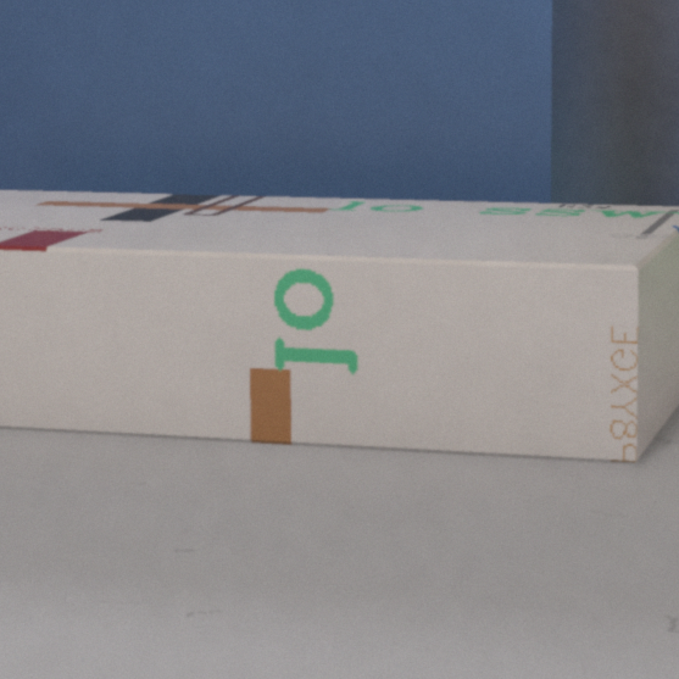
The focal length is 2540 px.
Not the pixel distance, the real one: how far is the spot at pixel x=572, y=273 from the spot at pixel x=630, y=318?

1.3 centimeters

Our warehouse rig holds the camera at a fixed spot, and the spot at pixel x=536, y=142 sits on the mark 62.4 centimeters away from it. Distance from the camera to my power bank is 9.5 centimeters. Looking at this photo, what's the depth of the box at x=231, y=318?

50.6 centimeters

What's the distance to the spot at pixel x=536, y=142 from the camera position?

62.4 centimeters

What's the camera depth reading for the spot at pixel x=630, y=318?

48.4 centimeters

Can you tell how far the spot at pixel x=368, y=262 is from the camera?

49.6 centimeters

